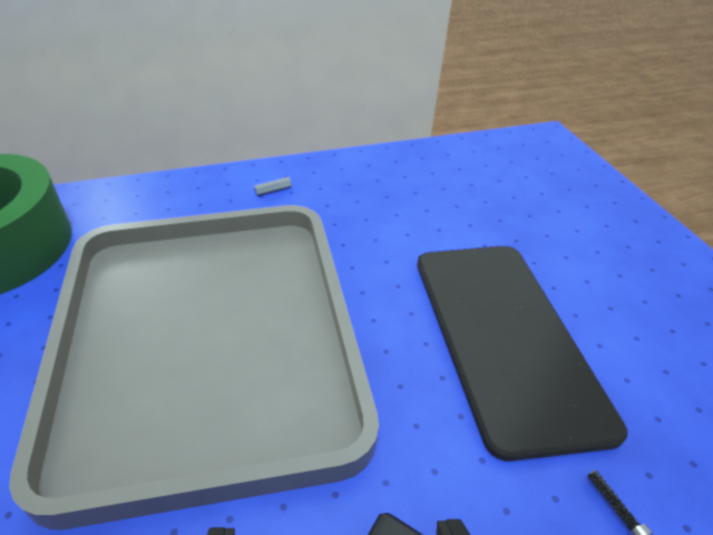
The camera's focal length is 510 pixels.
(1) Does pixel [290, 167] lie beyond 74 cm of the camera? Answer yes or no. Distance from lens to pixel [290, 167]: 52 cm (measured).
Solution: no
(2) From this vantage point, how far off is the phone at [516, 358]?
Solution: 34 cm
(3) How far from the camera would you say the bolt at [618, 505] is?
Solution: 28 cm
